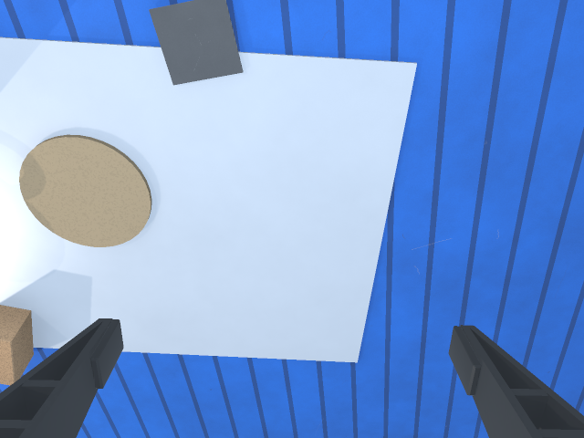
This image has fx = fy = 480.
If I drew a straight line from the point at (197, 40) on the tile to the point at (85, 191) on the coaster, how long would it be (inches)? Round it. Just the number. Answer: 6
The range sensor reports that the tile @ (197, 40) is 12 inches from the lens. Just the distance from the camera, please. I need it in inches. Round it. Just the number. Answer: 12
